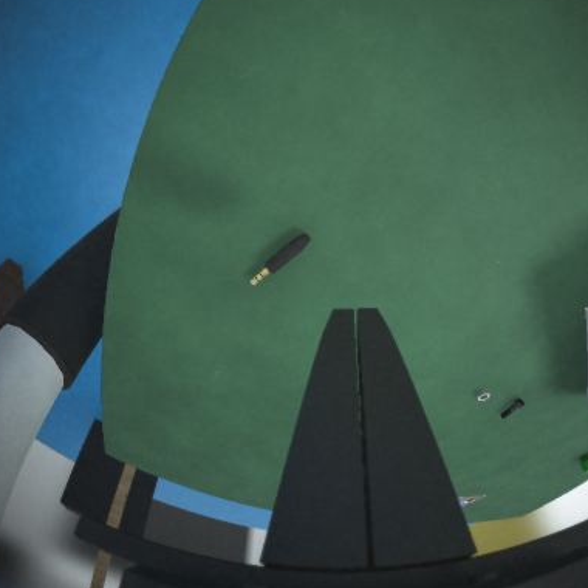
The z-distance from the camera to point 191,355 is 216 mm.
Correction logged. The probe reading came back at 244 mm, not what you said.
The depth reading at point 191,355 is 244 mm.
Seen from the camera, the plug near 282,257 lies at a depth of 175 mm.
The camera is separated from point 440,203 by 154 mm.
